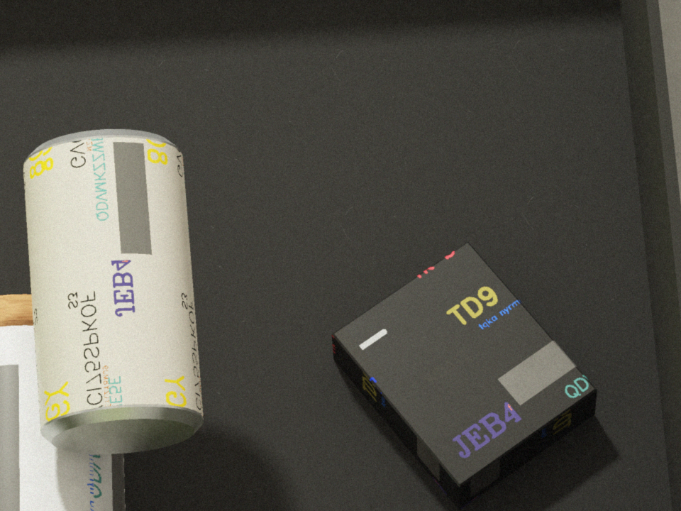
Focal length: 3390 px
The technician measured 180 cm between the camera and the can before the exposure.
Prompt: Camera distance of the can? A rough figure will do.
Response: 180 cm

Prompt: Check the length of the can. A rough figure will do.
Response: 18 cm

